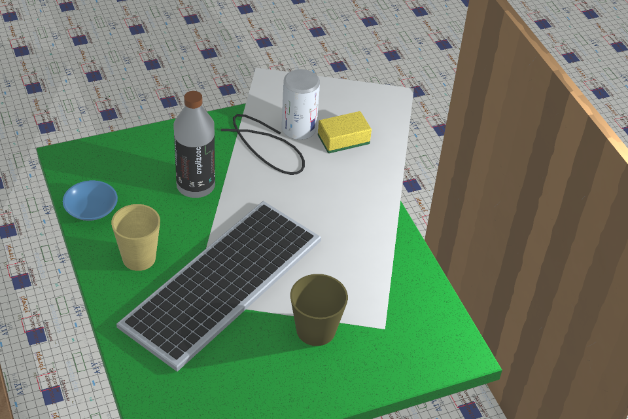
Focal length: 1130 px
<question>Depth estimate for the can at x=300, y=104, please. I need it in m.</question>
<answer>2.05 metres.</answer>
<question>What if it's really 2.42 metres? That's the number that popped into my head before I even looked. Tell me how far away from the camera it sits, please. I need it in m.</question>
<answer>2.05 metres.</answer>
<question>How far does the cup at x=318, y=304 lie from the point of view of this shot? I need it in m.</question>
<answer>1.82 metres.</answer>
